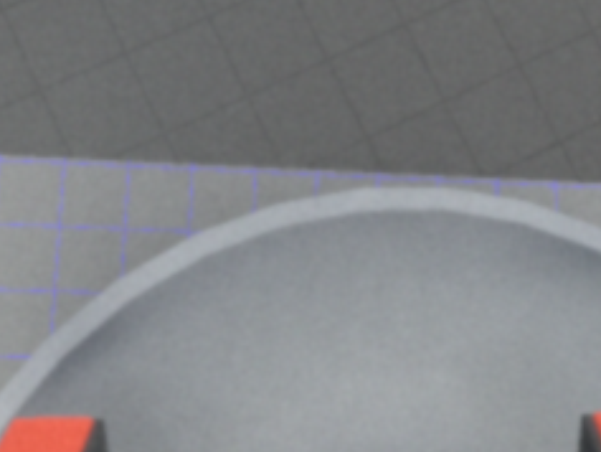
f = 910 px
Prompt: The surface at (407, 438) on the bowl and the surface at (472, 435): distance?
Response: roughly 1.2 centimeters

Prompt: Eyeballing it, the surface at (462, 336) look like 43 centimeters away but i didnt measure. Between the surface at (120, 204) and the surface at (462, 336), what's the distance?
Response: 6.4 centimeters or so.

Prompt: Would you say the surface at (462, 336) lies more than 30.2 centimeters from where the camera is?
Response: no

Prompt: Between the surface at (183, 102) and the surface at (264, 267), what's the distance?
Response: Straight line: 4.8 centimeters.

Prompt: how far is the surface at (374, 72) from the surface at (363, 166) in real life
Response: Just about 1.8 centimeters.

